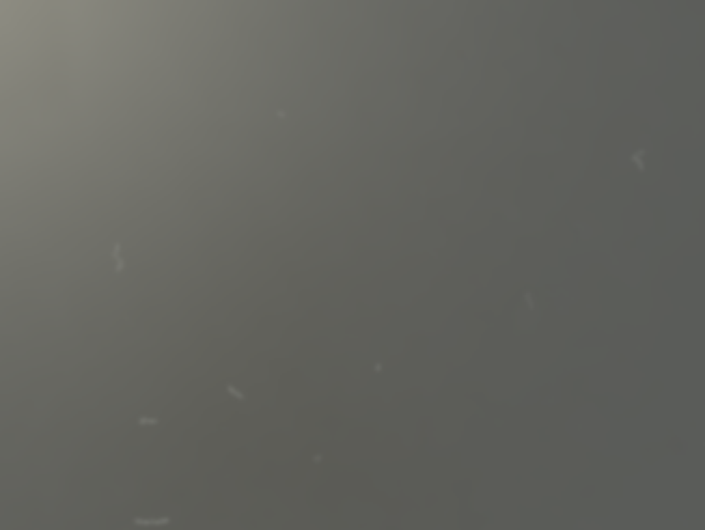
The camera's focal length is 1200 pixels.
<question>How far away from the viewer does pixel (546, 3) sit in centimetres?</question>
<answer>18.9</answer>
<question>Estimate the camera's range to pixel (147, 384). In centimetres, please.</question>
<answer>19.7</answer>
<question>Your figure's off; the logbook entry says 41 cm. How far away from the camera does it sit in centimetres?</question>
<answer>41</answer>
